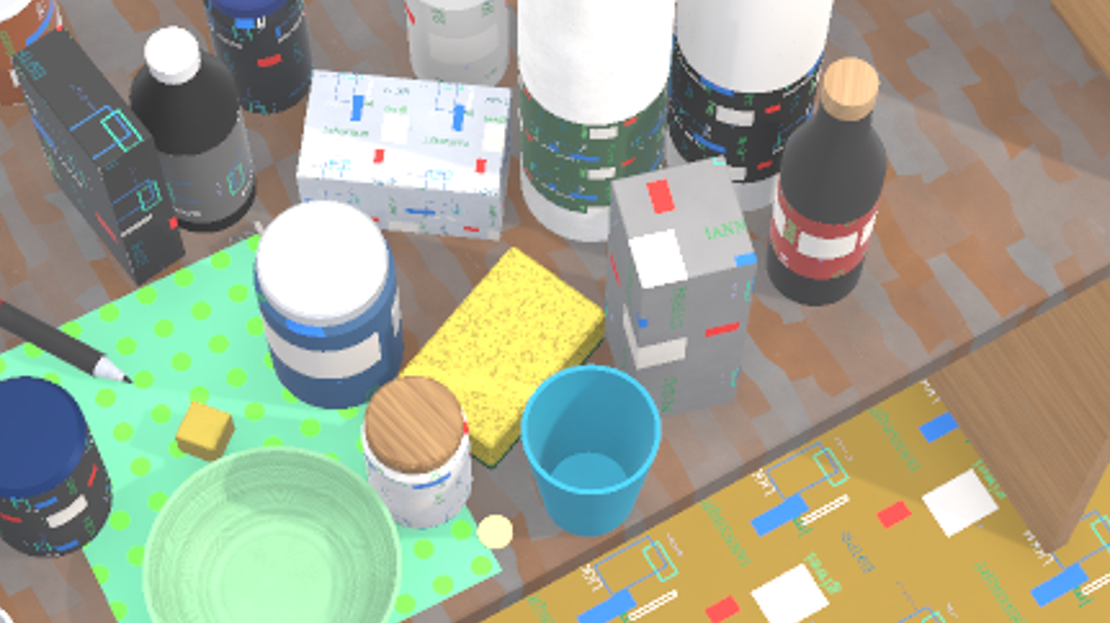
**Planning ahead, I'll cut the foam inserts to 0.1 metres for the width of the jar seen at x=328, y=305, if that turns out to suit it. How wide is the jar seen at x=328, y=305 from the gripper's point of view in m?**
0.08

